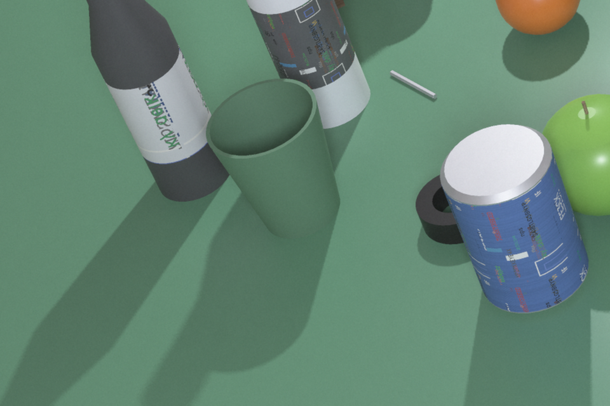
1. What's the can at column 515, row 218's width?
0.07 meters
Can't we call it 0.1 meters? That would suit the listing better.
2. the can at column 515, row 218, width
0.07 meters
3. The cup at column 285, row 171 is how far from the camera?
1.51 meters
